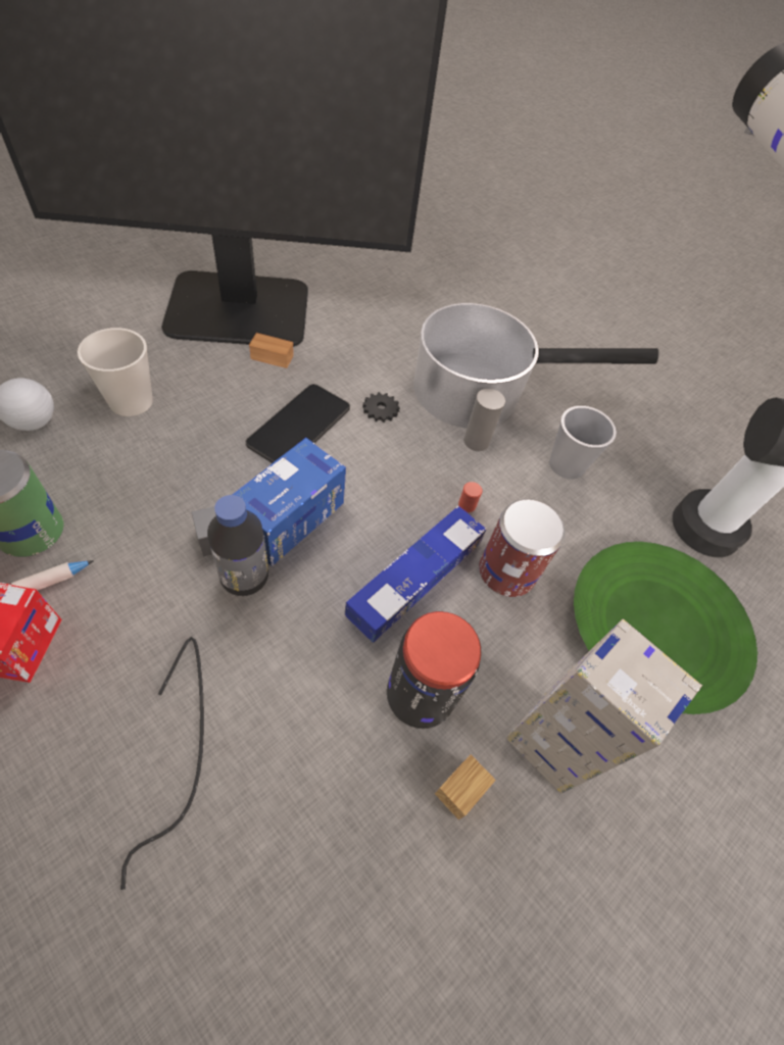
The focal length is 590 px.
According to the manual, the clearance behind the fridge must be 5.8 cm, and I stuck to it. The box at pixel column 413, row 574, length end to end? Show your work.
Distance from the camera ≈ 69.8 cm
Endpoints: (355, 626), (472, 517)
Apparent size = √((472 - 355)² + (626 - 517)²) = 160 px
True size = distance from the camera · apparent size / focal length = 69.8 · 160 / 590 = 18.9 cm
